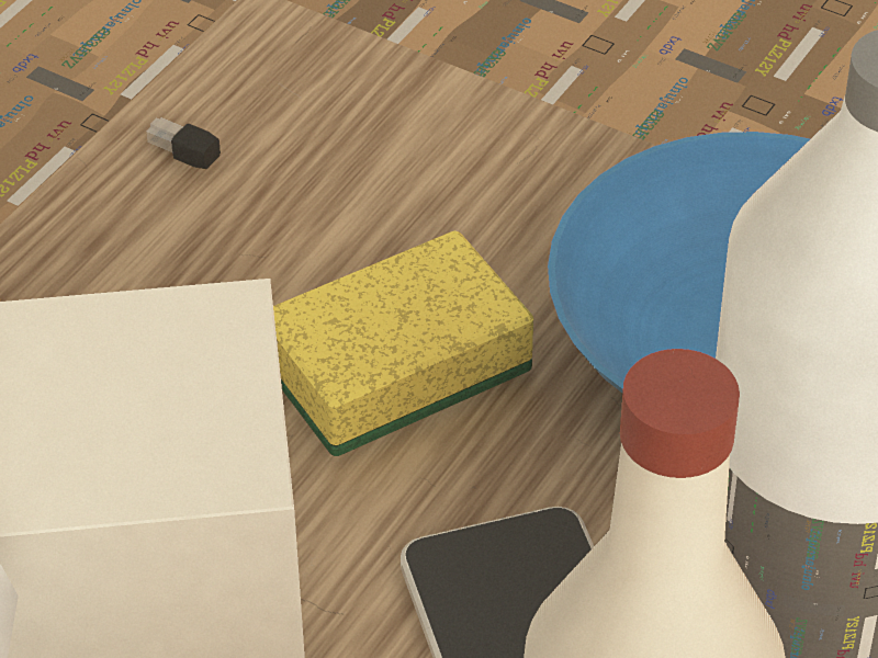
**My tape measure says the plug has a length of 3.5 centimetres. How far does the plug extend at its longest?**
3.5 centimetres

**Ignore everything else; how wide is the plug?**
1.8 centimetres

